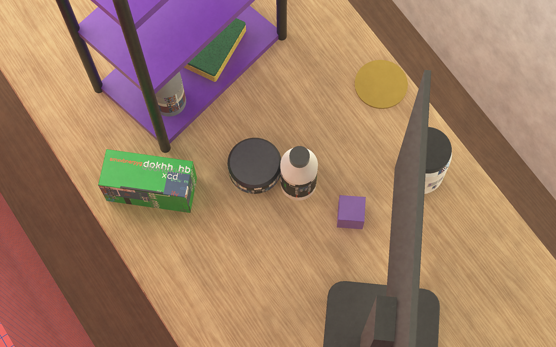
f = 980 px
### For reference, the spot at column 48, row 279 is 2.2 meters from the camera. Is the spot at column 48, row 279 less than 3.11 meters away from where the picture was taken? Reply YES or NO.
YES

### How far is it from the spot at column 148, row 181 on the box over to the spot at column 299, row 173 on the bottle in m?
0.25

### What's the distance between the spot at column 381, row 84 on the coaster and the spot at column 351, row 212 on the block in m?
0.27

